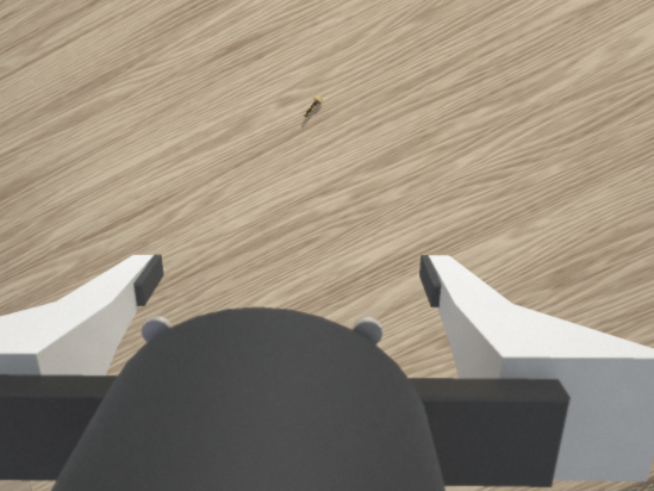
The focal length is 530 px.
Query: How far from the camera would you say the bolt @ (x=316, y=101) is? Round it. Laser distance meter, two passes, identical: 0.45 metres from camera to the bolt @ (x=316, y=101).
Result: 0.45 metres
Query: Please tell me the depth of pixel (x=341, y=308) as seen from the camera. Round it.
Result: Roughly 0.41 metres
